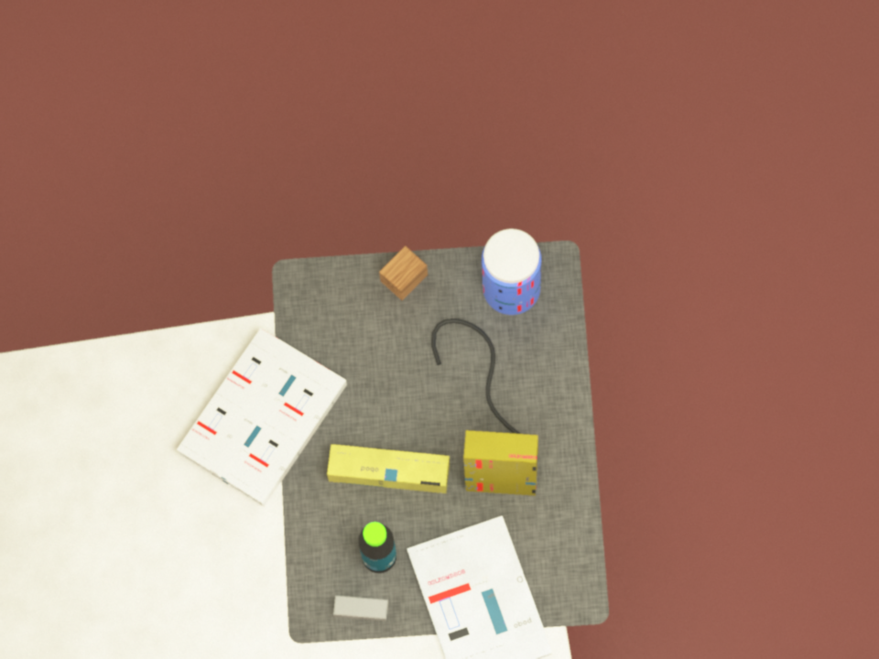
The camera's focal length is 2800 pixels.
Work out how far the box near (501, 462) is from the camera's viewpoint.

The box near (501, 462) sits about 379 centimetres away.

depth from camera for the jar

389 centimetres from the camera.

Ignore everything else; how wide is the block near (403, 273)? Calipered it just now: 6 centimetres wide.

6 centimetres

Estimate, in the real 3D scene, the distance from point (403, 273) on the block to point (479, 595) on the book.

It comes to 46 centimetres.

